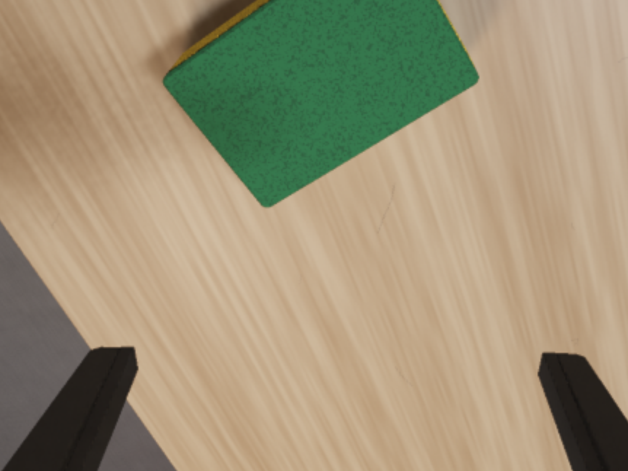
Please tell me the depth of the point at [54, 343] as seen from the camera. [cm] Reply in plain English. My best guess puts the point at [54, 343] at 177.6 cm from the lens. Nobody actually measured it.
The point at [54, 343] has a depth from the camera of 161.1 cm.
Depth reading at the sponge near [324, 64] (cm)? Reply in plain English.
Relative to the camera, the sponge near [324, 64] sits at a depth of 25.3 cm.
